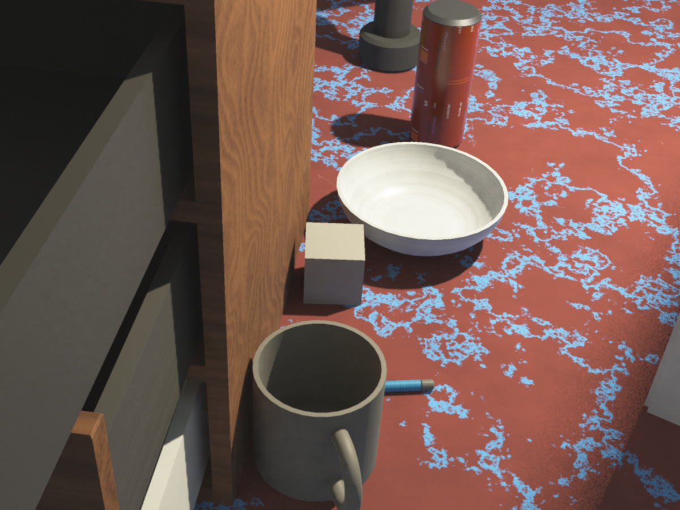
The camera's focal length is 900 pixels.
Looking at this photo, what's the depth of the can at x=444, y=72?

32 inches

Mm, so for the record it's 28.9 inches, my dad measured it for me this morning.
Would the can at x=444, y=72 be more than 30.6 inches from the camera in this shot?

No

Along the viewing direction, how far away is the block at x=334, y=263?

23.5 inches

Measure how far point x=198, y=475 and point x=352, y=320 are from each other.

6.8 inches

